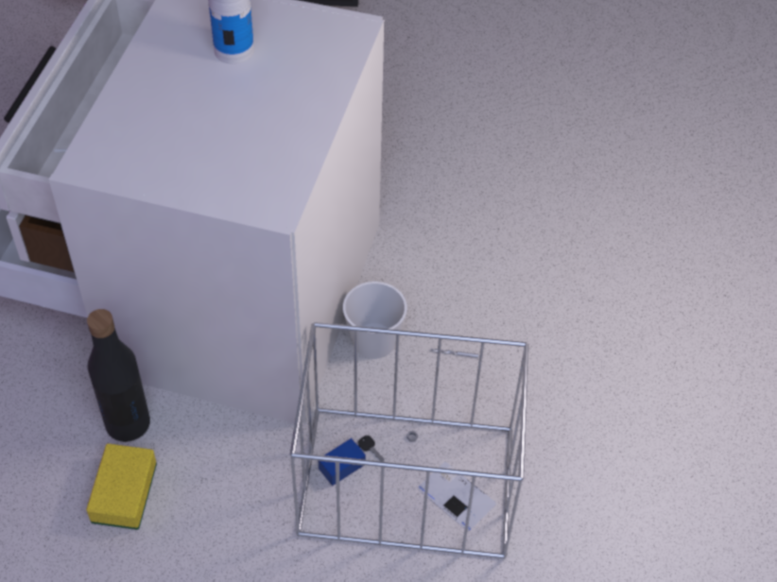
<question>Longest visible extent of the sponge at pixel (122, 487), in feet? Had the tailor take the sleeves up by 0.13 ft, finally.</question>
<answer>0.3 ft</answer>
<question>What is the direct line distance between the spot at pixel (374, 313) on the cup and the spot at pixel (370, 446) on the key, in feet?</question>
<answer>0.7 ft</answer>
